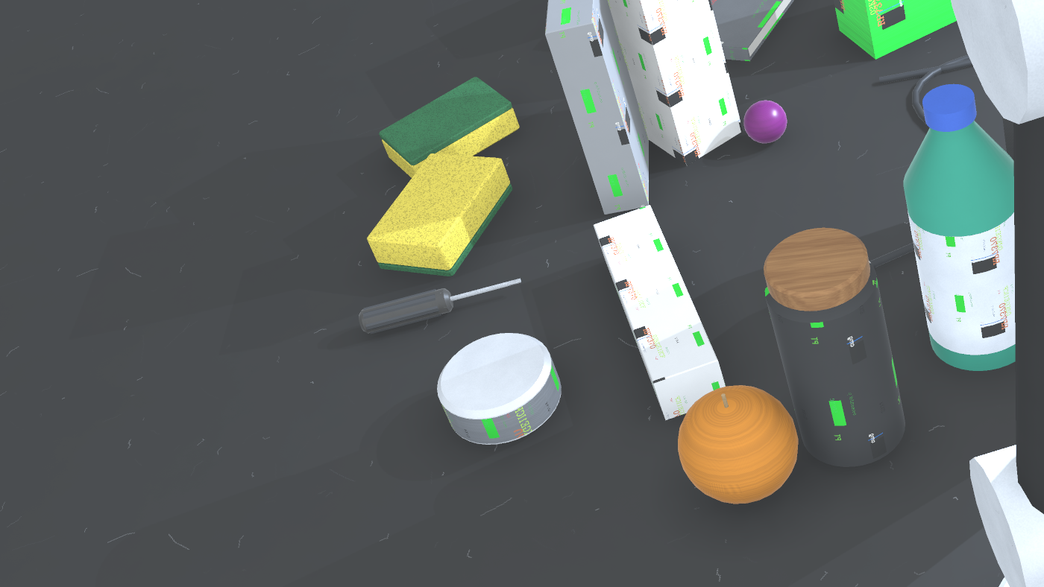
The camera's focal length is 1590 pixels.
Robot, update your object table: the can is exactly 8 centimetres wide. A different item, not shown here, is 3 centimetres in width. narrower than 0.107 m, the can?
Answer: Yep.
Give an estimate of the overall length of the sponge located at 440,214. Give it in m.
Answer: 0.116 m.
